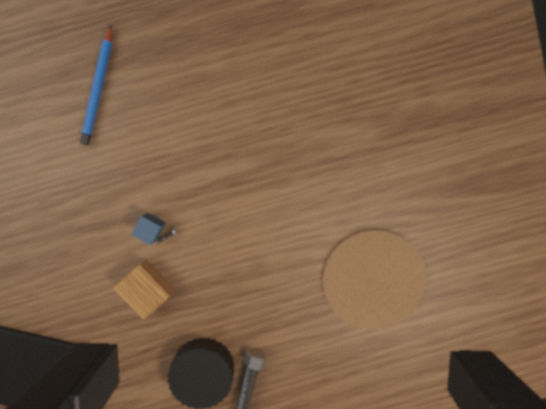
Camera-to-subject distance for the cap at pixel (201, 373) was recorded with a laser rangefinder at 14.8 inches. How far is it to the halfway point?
7.4 inches
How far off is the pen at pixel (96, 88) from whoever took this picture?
about 13.8 inches
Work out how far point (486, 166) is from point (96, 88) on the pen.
about 14.3 inches
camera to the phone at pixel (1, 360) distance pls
about 15.2 inches
